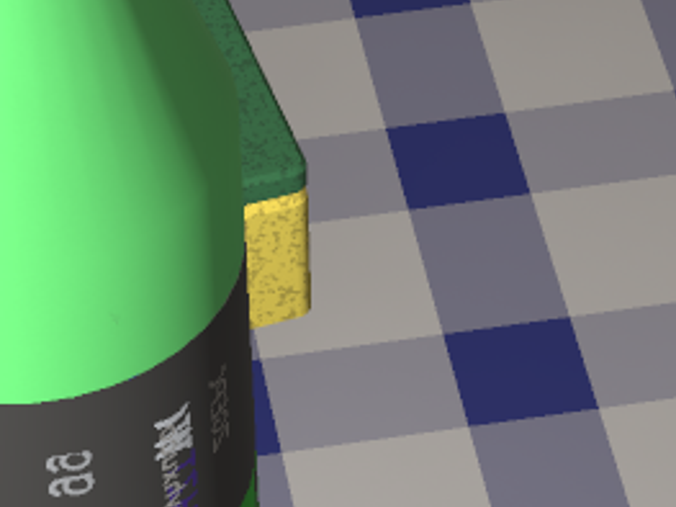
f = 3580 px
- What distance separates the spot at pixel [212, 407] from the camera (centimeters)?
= 47.8
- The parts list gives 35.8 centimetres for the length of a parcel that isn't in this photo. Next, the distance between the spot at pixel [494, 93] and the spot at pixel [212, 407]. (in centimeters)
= 20.7
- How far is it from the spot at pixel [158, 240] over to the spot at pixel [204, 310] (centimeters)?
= 1.9
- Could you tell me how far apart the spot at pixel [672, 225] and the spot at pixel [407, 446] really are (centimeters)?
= 7.2
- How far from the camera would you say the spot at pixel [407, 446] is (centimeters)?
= 60.9
